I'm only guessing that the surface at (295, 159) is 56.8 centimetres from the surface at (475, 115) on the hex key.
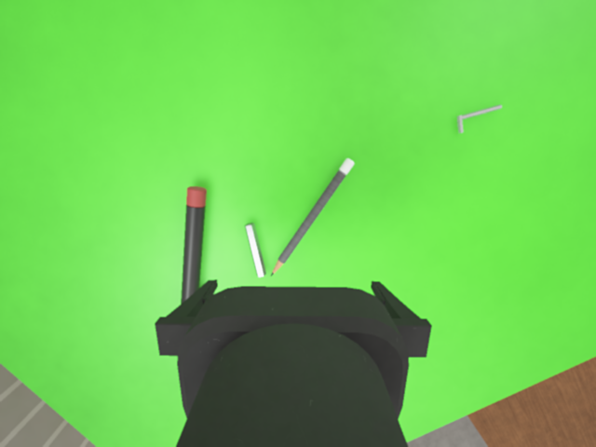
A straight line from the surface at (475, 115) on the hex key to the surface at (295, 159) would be 13.8 centimetres long.
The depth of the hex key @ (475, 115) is 20 centimetres.
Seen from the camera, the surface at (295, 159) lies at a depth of 20.8 centimetres.
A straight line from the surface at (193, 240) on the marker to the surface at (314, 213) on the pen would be 9.7 centimetres long.
